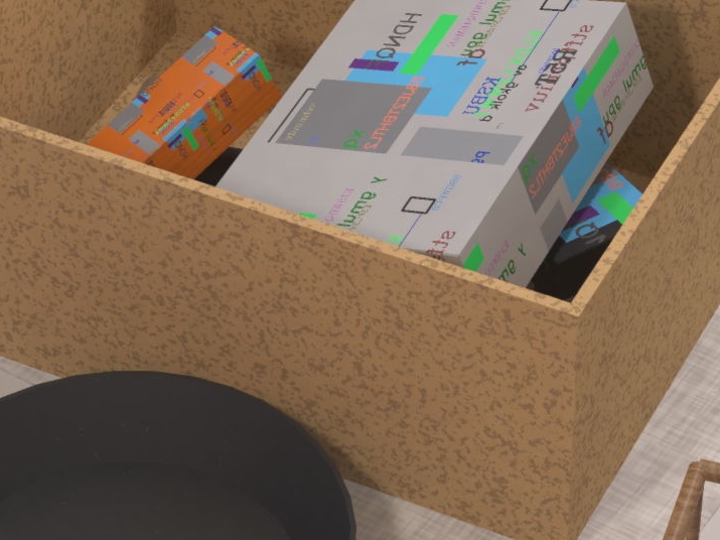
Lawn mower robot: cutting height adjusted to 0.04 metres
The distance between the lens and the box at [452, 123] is 1.59 metres.
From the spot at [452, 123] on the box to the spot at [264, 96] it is 0.16 metres.
